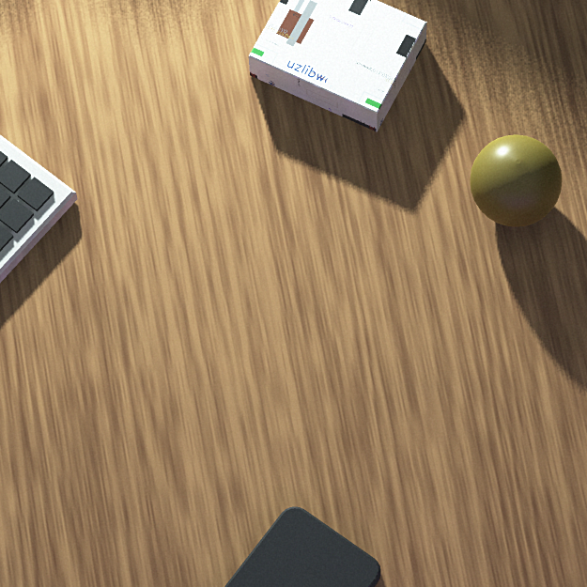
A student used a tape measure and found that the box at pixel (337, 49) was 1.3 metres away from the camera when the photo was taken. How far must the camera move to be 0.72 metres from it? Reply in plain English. Going by the figure you gave, it's 0.58 metres.
